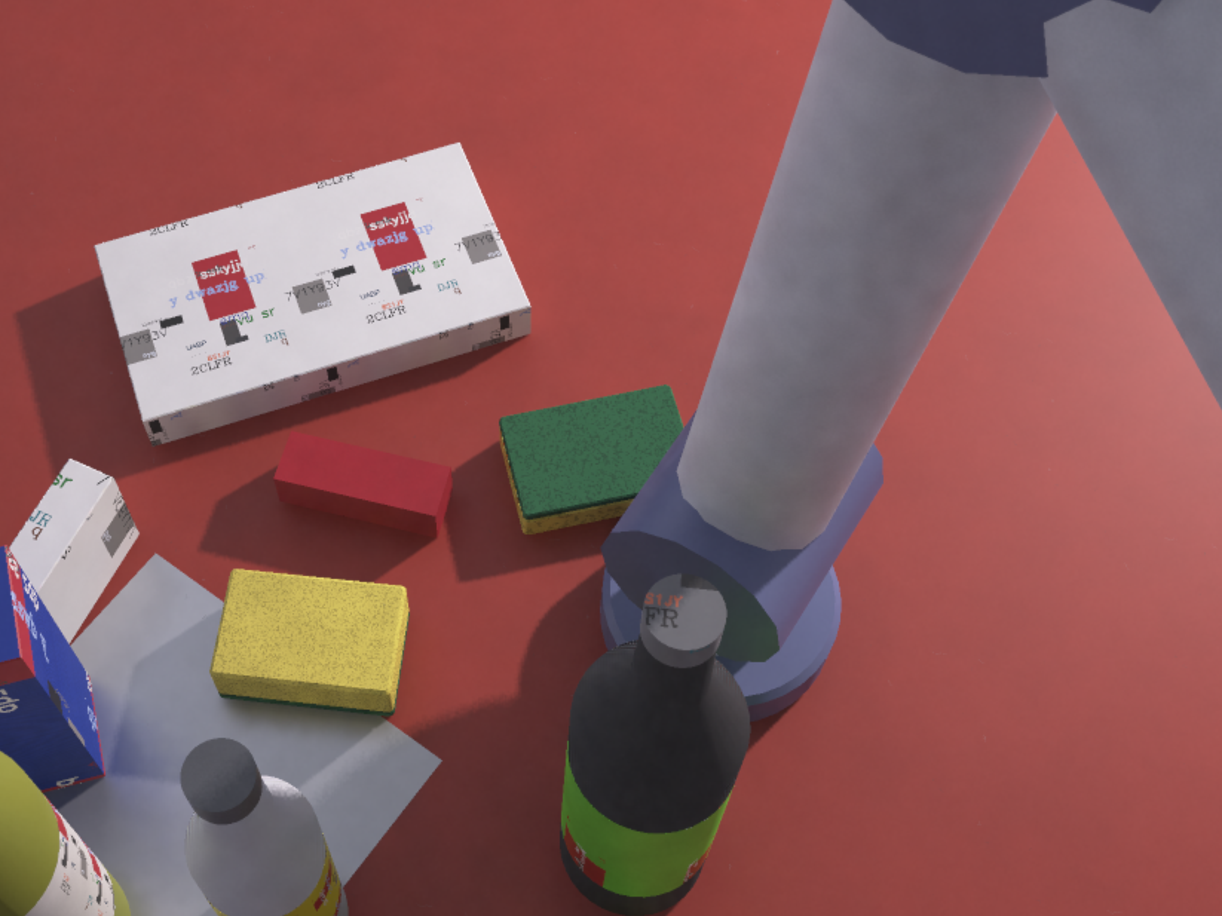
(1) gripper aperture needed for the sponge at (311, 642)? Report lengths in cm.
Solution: About 6.9 cm.
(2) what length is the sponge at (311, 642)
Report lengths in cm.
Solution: About 10.1 cm.
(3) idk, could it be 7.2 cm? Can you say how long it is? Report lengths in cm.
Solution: About 10.1 cm.
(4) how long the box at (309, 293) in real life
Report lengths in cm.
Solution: About 24.1 cm.
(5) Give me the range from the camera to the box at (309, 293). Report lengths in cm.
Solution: About 98.4 cm.
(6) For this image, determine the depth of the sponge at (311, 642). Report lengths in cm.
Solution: About 86.7 cm.
